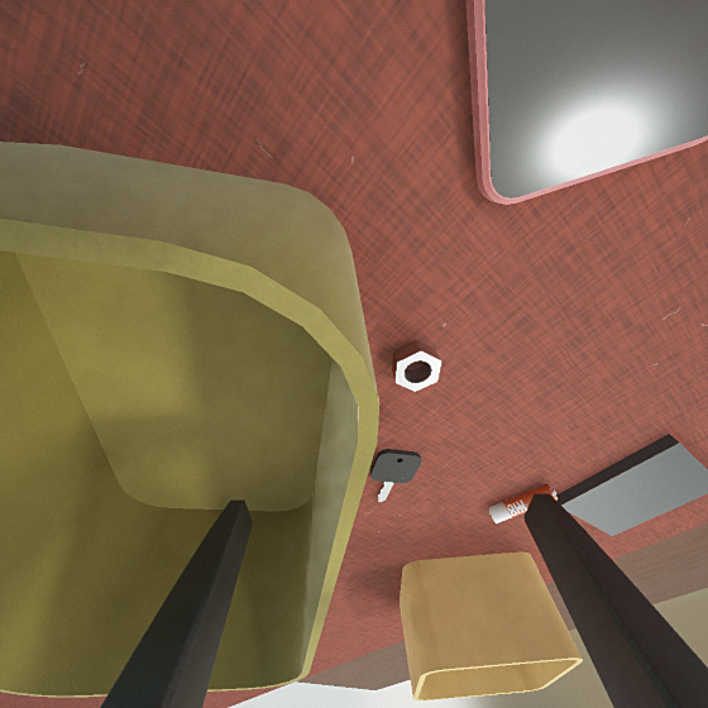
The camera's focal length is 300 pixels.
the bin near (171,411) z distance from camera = 15 centimeters
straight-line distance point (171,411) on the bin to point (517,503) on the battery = 22 centimeters
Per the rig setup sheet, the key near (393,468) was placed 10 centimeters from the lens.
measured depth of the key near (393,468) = 10 centimeters
